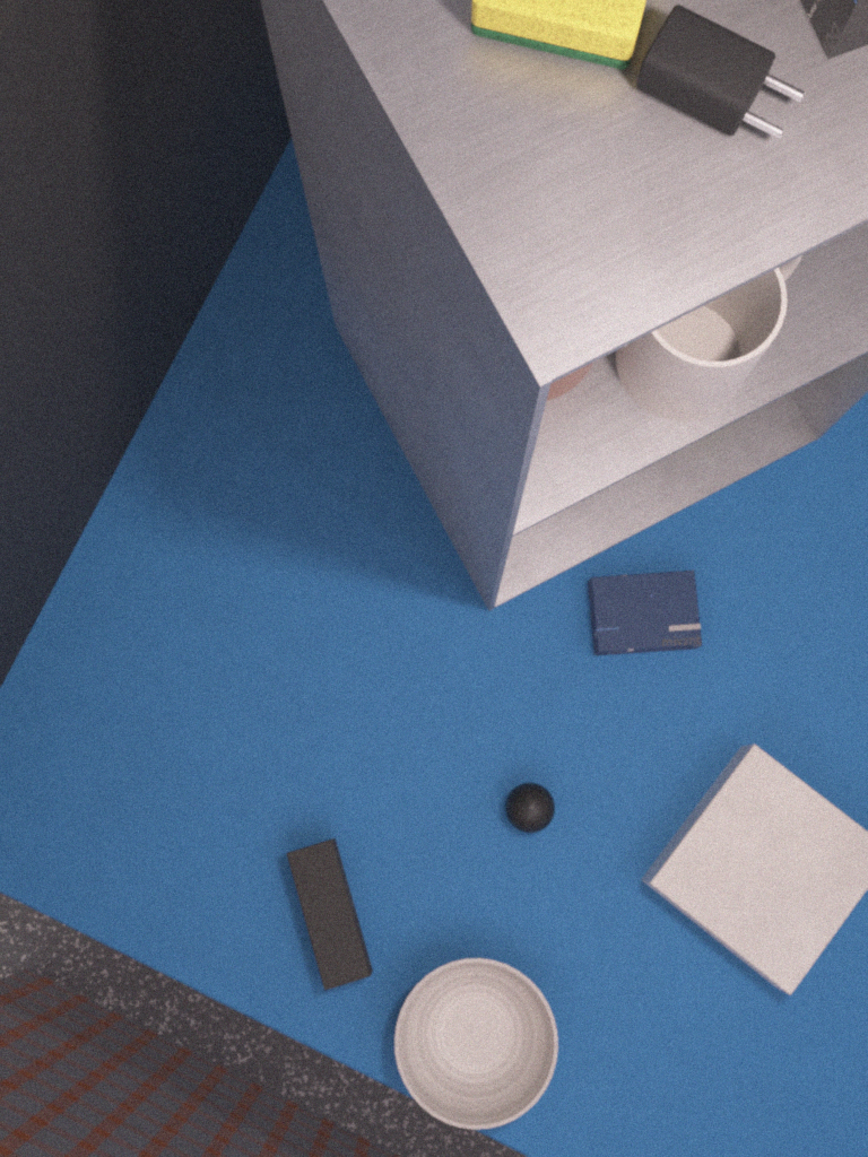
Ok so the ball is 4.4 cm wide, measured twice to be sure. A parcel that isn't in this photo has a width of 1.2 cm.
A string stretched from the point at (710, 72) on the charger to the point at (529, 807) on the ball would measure 73.3 cm.
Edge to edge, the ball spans 4.4 cm.
